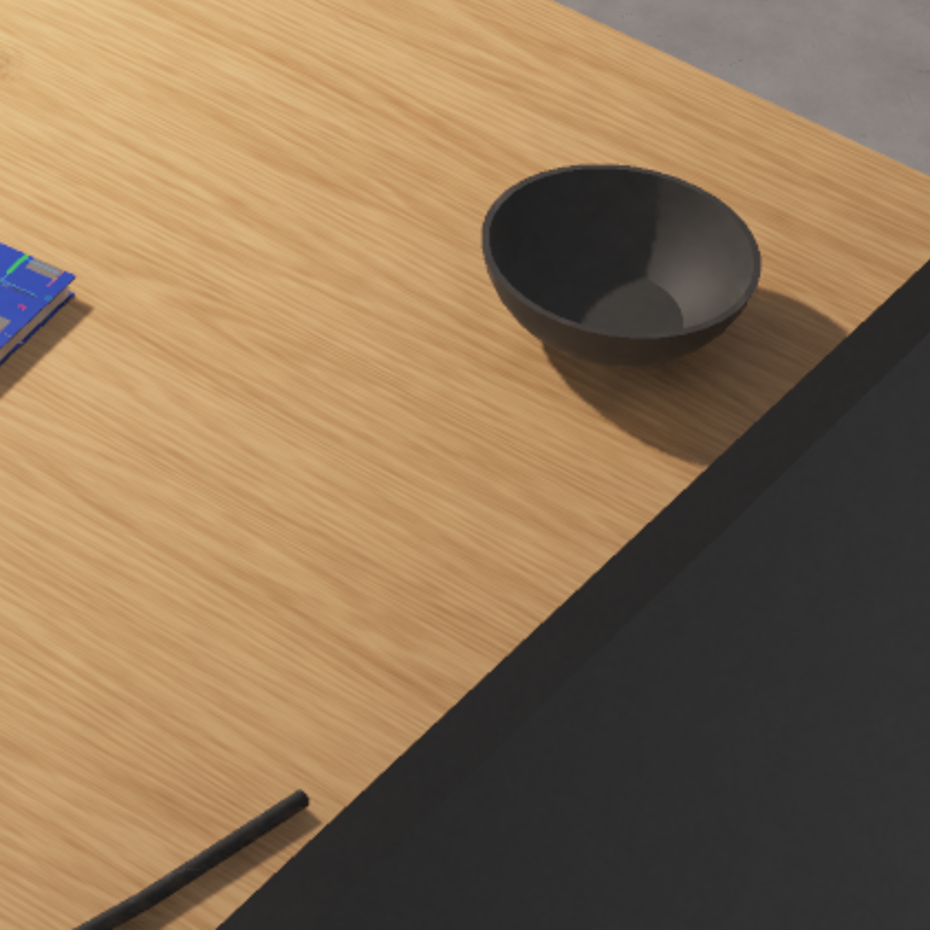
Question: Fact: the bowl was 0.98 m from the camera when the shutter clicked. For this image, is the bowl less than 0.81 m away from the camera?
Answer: no

